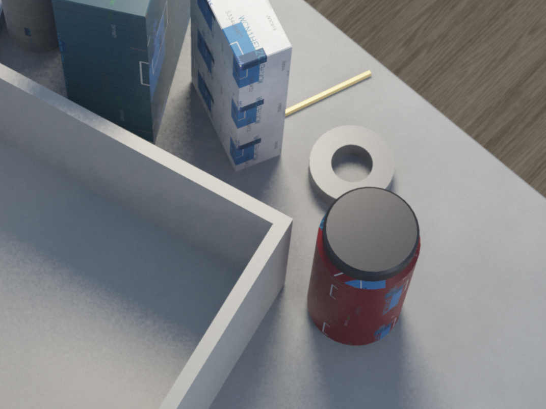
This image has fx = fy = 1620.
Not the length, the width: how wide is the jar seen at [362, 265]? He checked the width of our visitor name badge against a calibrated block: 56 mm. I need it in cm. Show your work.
Distance from the camera ≈ 109.7 cm
Opposite edges: (313, 258), (412, 274)
Size in pixels = √((412 - 313)² + (274 - 258)²) = 100 px
Real size = distance from the camera × size in pixels / focal length = 109.7 × 100 / 1620 = 6.8 cm
